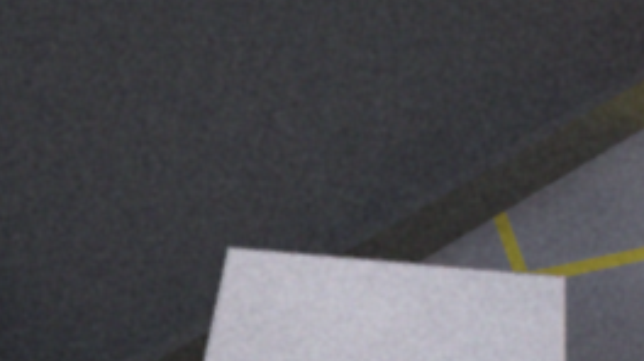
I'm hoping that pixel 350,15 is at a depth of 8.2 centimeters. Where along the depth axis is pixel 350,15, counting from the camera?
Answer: ~24.2 centimeters.
